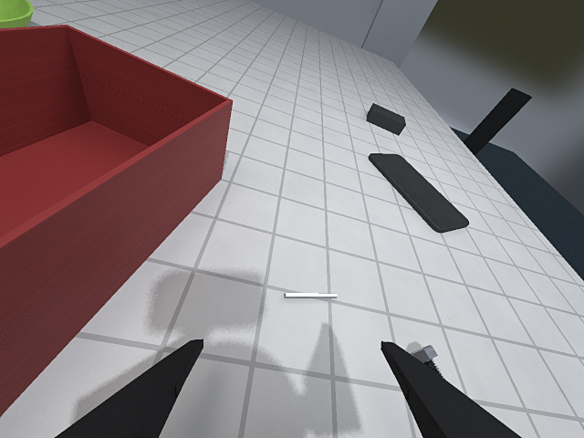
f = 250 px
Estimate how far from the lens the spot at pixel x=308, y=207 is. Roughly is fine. 10 in
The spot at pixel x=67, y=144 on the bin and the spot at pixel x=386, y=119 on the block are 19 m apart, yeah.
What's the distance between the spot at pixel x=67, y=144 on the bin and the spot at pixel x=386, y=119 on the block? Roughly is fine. Roughly 19 in. The 19 m figure must have the wrong number or unit.
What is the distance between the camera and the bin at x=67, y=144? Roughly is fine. 8 in
